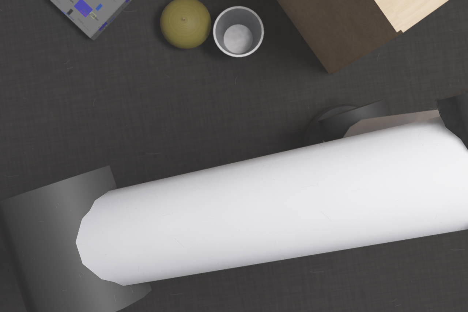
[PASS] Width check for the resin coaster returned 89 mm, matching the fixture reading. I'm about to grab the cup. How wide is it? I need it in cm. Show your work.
Distance from the camera ≈ 110.1 cm
Edges: (213, 31), (263, 31)
Size in the image = 263 − 213 = 50 px
Focal length ≈ 740 px
Real size = distance from the camera × size in the image ÷ focal length = 110.1 × 50 ÷ 740 = 7.4 cm
